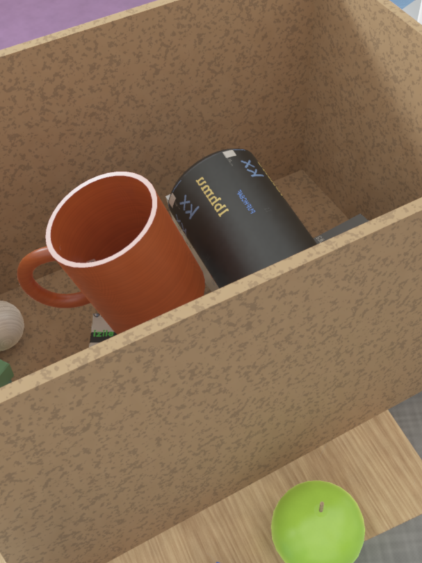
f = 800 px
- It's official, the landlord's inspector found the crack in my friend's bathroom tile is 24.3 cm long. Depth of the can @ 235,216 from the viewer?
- 53.5 cm
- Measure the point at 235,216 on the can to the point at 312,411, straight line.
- 14 cm
